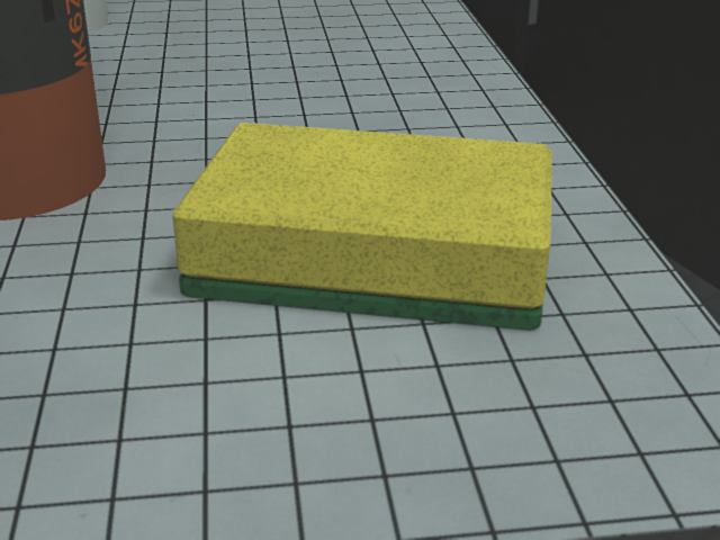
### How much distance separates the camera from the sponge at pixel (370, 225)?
Looks like 25 cm.

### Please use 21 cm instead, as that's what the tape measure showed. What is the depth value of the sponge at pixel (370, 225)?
That's given as 21 cm.

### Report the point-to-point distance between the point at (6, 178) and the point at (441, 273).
11.7 cm

